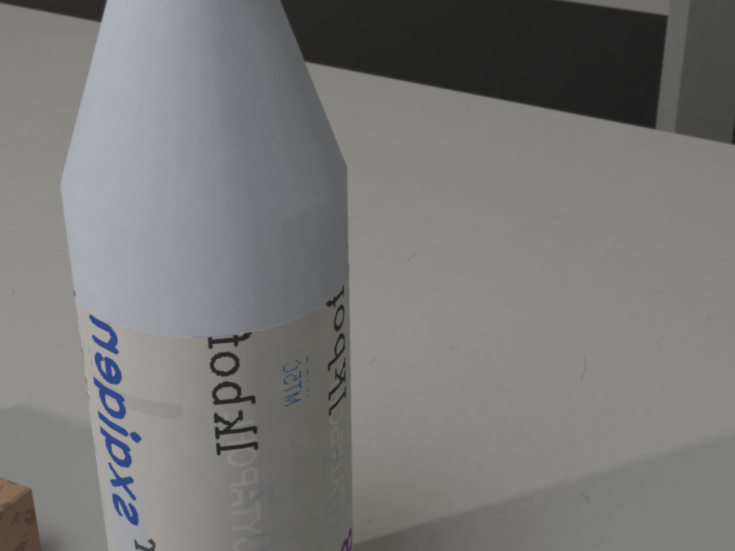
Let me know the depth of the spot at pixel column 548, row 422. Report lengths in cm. 41.4 cm
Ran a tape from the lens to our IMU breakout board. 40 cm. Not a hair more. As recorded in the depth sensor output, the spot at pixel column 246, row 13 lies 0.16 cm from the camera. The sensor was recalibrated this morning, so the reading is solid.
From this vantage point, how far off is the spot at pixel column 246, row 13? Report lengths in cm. That 0.16 cm doesn't fit this picture. I'd estimate 22.6 cm.
